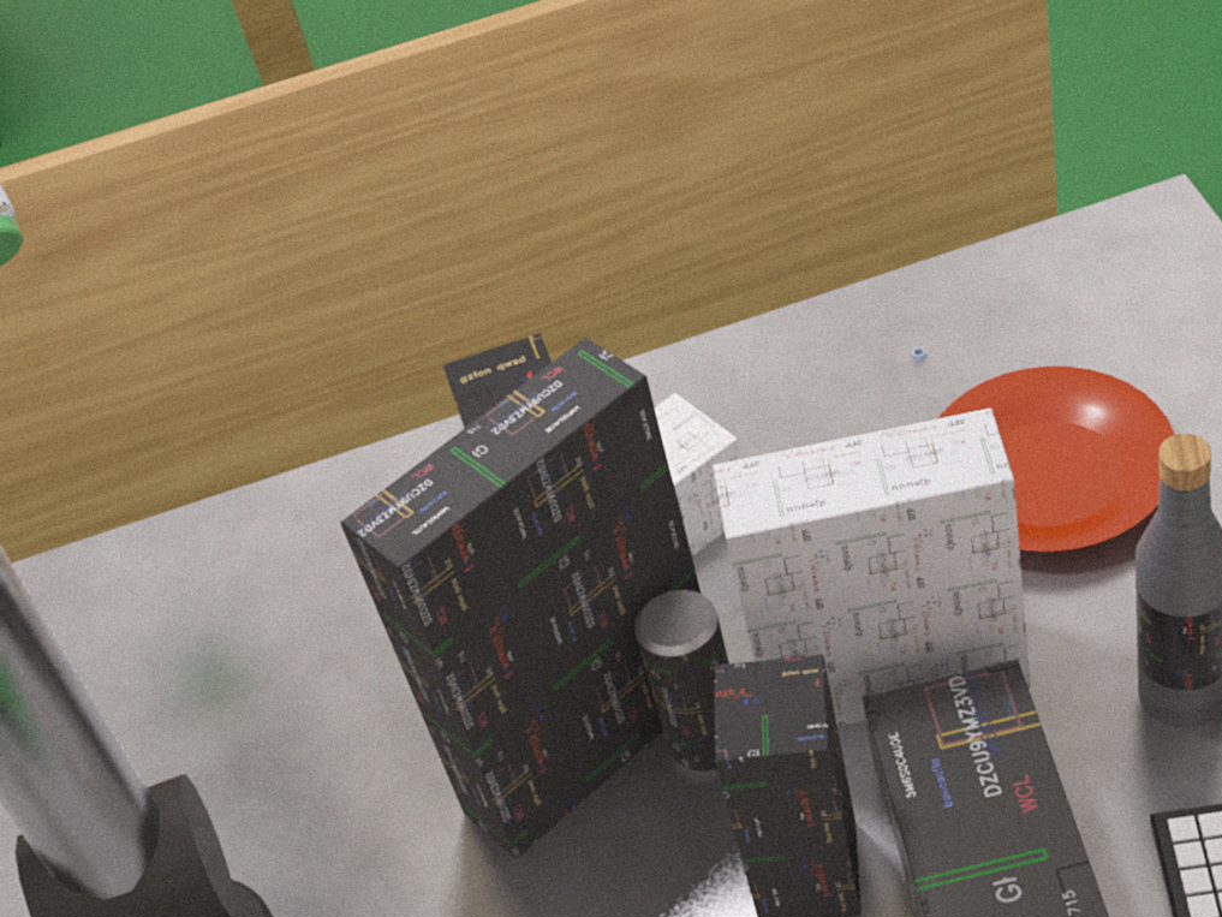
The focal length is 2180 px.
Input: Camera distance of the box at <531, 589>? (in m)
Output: Roughly 1.3 m.
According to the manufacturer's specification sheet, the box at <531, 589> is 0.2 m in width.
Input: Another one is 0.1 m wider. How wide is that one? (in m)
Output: Going by the figure you gave, it's 0.3 m.
